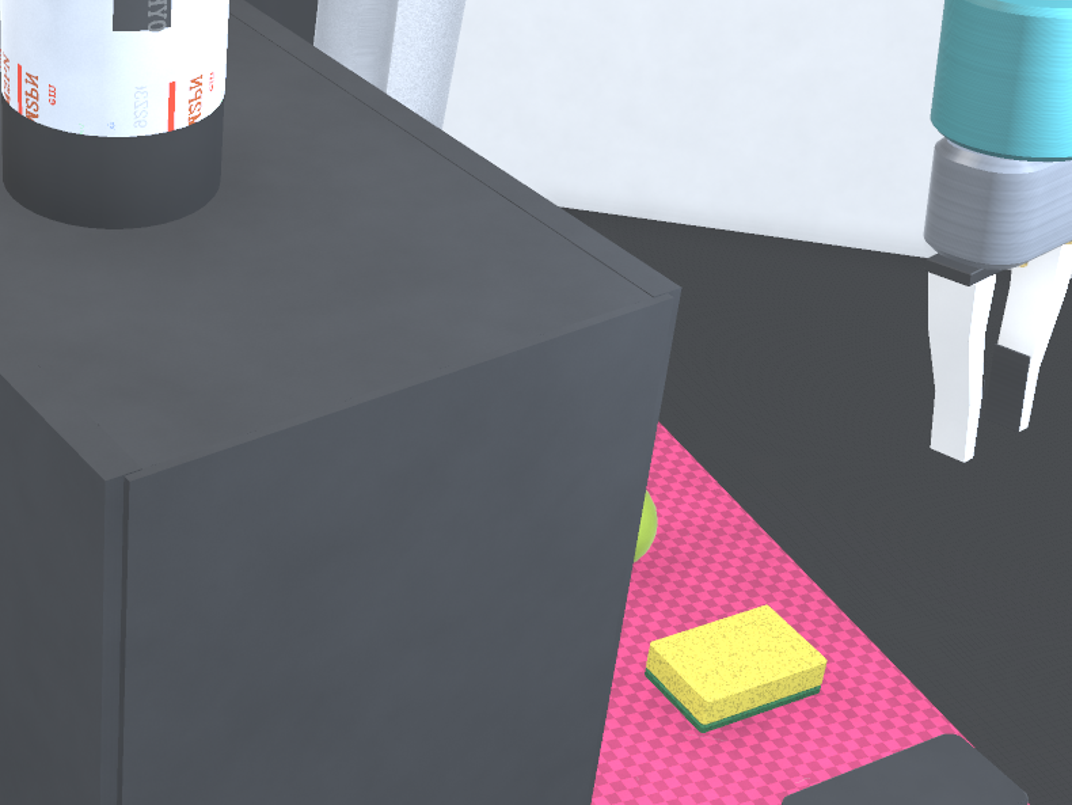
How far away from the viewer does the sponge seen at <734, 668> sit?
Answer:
4.4 ft
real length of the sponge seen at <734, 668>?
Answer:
0.3 ft
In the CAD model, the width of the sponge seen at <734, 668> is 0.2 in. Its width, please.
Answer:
That 0.2 in doesn't fit this picture. I'd estimate 0.2 ft.
